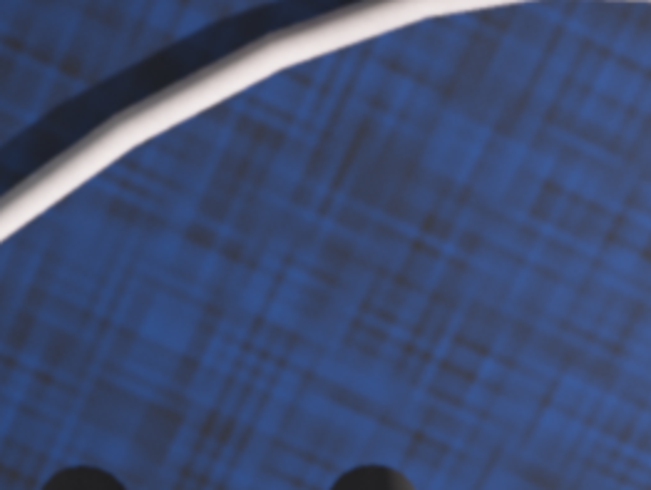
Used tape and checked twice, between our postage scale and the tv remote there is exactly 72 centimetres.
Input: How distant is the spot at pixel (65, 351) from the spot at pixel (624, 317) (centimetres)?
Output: 10.4 centimetres
